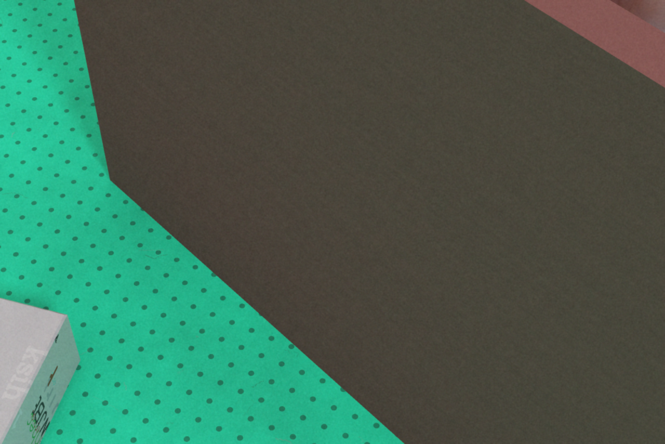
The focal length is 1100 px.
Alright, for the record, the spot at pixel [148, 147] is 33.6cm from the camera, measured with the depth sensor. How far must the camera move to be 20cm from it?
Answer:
Going by the figure you gave, it's 13.6cm.
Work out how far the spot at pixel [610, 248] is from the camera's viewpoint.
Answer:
The camera is 20.1cm from the spot at pixel [610, 248].
